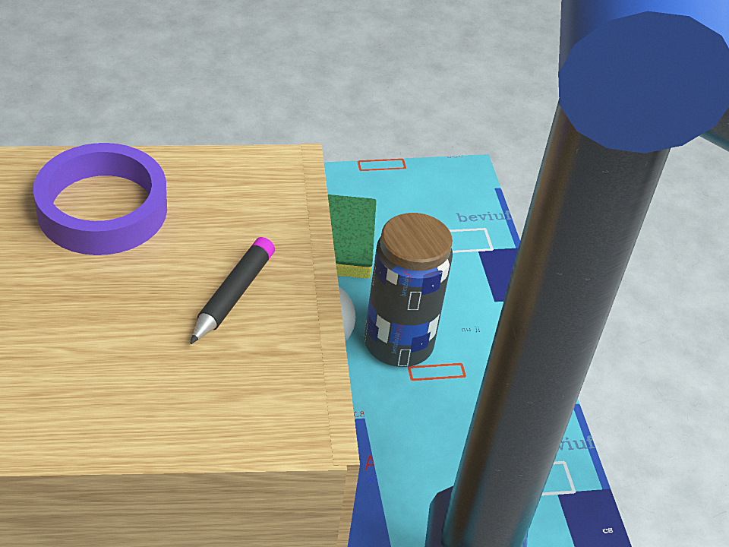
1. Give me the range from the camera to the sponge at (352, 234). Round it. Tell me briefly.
Somewhere near 50 inches.
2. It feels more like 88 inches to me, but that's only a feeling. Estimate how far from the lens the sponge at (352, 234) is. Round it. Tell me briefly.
50 inches.
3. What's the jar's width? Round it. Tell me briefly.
Somewhere near 3 inches.
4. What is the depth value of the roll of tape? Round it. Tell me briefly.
Close to 33 inches.
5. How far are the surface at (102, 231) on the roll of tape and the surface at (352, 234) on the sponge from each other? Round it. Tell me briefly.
~19 inches
